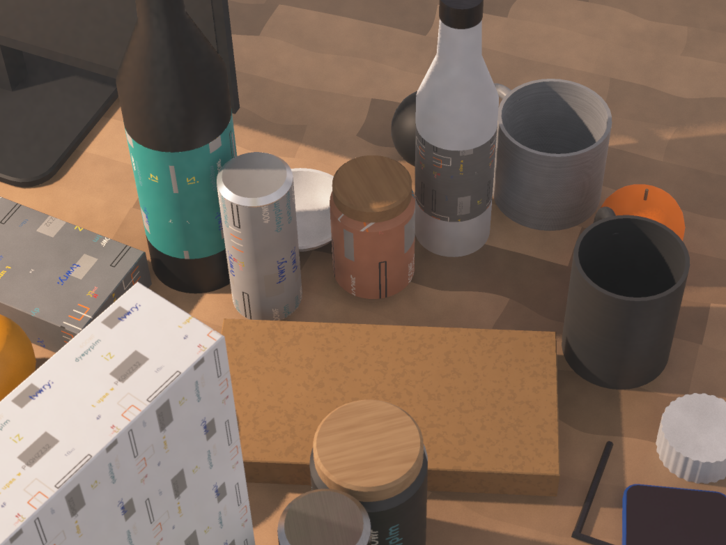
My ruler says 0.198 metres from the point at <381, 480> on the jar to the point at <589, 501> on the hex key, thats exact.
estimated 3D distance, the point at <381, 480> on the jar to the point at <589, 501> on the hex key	0.198 metres
